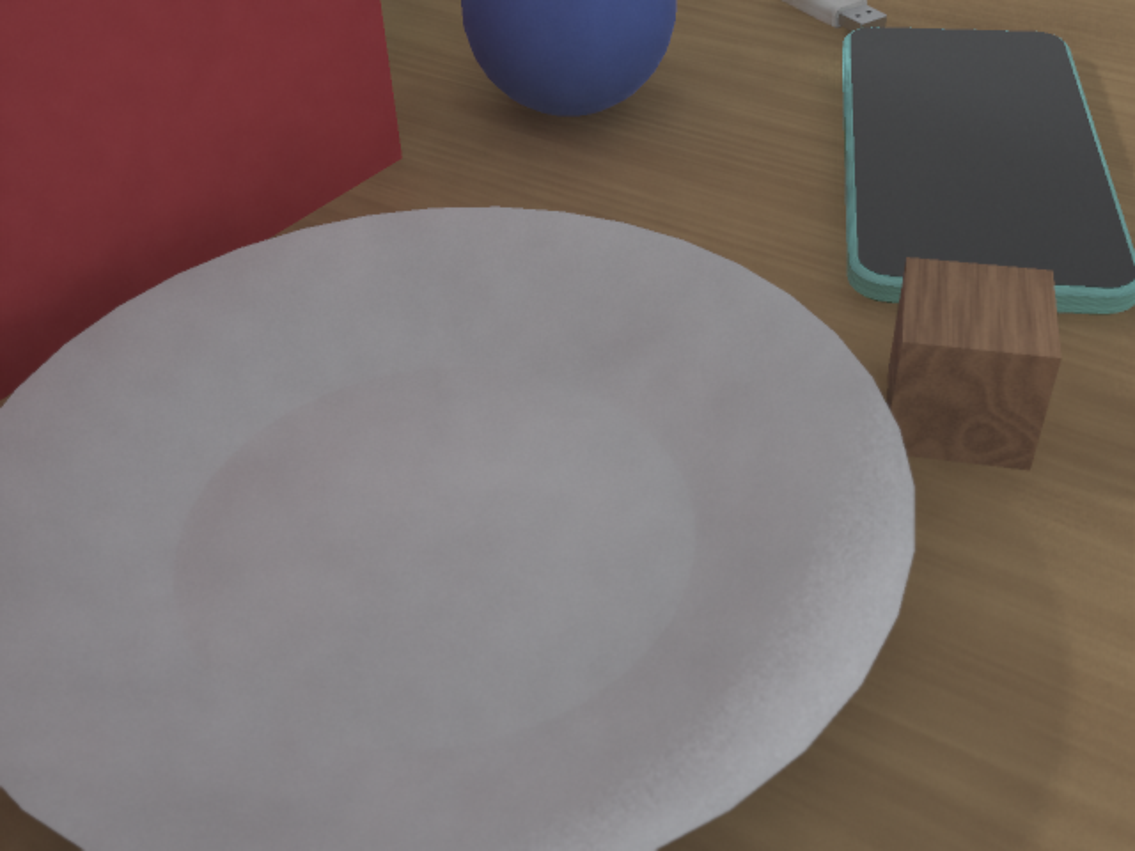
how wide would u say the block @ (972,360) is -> 3.4 cm
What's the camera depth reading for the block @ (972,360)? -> 26.7 cm
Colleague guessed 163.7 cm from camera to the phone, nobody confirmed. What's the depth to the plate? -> 26.8 cm
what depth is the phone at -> 36.6 cm
